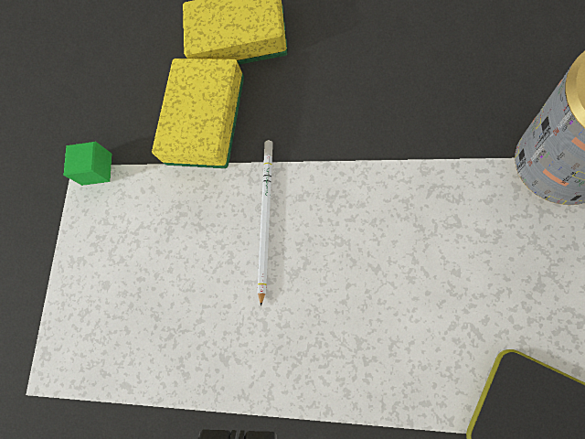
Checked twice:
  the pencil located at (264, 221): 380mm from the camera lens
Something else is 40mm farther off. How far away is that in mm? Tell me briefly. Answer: It works out to 420mm.
